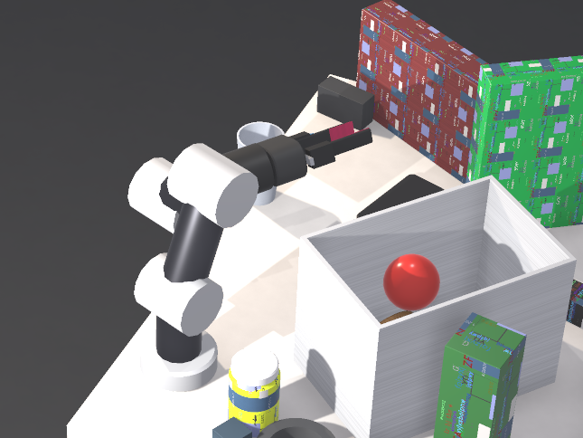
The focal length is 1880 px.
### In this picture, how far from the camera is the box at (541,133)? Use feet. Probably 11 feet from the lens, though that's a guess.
8.9

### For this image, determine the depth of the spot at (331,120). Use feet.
9.9

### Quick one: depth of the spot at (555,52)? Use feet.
15.3

